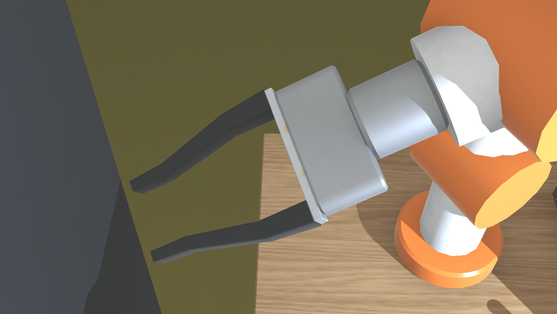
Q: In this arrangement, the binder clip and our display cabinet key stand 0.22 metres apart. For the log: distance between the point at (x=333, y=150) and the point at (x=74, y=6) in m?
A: approx. 2.046 metres
